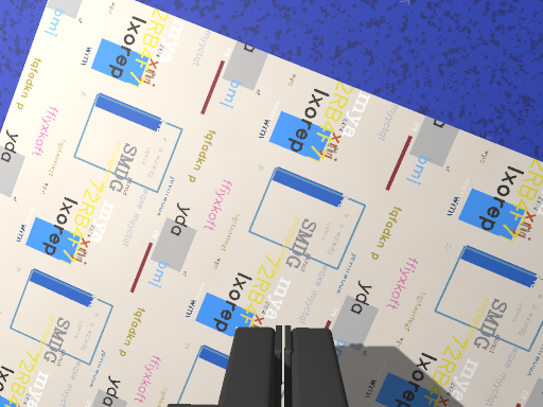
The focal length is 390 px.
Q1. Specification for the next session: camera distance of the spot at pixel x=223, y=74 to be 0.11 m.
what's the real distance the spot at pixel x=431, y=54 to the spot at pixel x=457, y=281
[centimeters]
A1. ~9.9 centimeters

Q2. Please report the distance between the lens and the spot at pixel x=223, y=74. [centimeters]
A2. ~17.6 centimeters

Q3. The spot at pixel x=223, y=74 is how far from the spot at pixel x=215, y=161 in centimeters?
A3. ~3.9 centimeters

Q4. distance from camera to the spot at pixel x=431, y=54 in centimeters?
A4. ~16.9 centimeters

